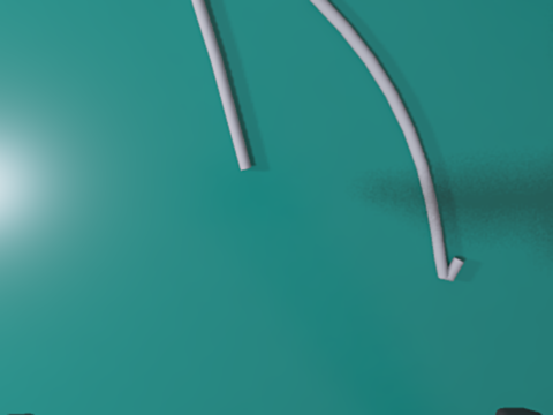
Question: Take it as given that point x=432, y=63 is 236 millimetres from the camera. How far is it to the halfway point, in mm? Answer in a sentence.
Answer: That would be 118 millimeters.

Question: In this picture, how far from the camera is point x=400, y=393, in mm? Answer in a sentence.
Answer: The depth is 270 millimeters.

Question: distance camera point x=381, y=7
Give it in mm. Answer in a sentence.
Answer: The camera is 229 millimeters from point x=381, y=7.

